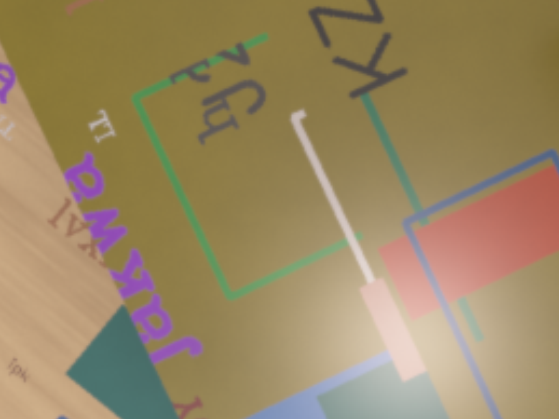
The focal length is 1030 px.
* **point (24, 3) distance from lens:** 0.236 m
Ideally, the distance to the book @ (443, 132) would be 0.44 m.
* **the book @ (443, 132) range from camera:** 0.237 m
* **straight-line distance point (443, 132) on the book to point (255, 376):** 0.07 m
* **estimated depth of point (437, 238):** 0.235 m
